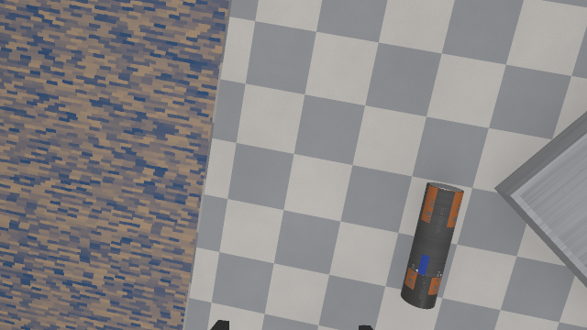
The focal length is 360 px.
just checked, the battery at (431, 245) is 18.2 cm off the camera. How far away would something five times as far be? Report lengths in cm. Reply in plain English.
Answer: It works out to 91 cm.
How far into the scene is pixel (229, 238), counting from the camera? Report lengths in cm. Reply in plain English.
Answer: The camera is 20.9 cm from pixel (229, 238).
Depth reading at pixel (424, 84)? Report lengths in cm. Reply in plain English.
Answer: 18.7 cm.
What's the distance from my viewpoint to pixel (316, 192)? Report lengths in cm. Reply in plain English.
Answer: The camera is 20.1 cm from pixel (316, 192).
